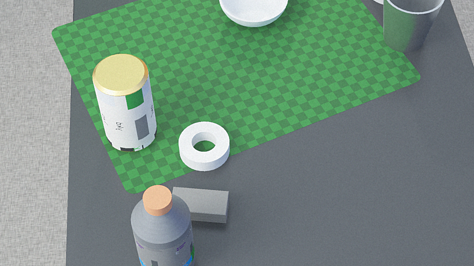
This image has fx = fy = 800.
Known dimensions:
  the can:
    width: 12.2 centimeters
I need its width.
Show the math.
Real span ≈ 12.2 cm (given)
No estimate is needed, so the answer is 12.2 cm.
